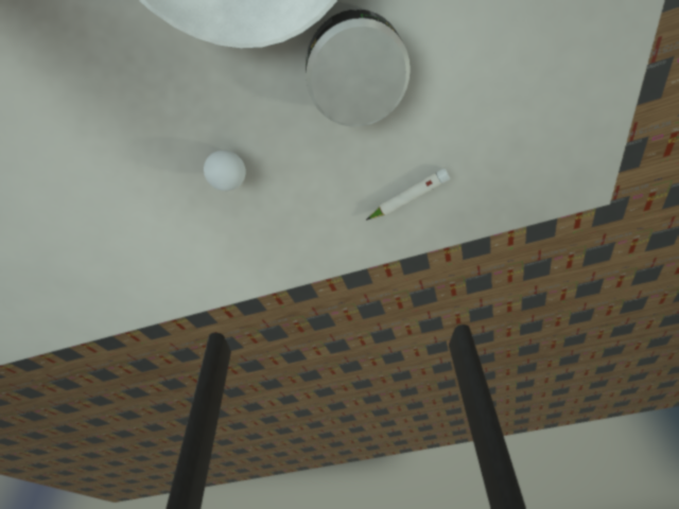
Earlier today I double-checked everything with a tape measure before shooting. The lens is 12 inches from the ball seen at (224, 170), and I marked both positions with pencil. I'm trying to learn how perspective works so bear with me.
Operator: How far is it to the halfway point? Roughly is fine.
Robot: 6 inches
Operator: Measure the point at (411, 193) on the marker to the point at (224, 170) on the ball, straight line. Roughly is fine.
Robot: around 7 inches
